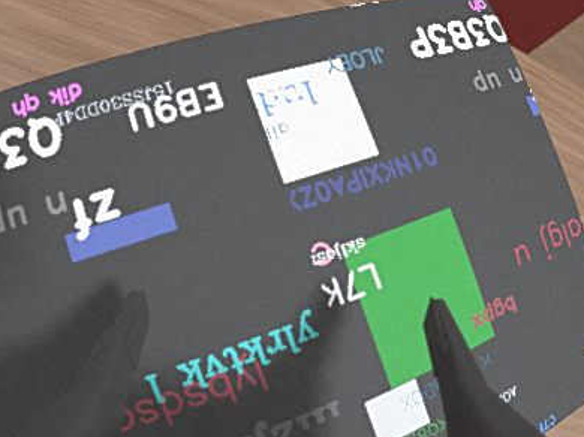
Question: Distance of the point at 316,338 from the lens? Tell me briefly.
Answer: The point at 316,338 sits 155 millimetres from the camera.

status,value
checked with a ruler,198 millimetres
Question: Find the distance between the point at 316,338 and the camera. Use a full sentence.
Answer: The distance between the lens and the point at 316,338 is 198 millimetres.

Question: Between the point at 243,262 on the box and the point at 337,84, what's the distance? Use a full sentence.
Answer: Taking depth into account, the point at 243,262 on the box and the point at 337,84 are 86 millimetres apart.

